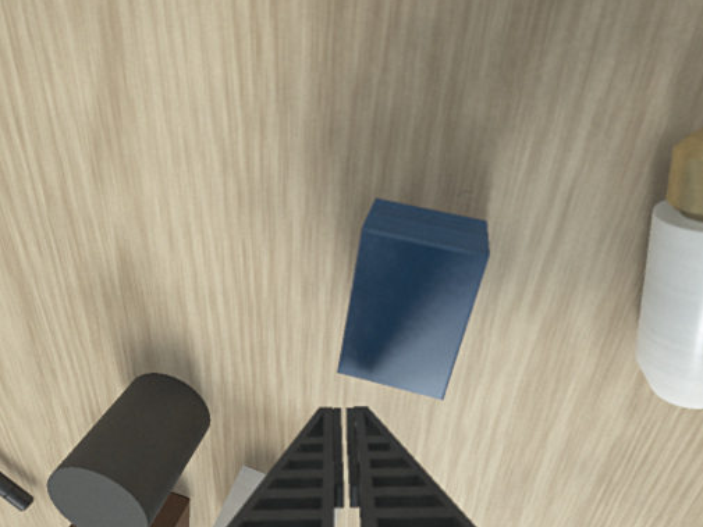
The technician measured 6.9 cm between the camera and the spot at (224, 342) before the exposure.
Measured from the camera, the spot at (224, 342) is 6.9 cm away.
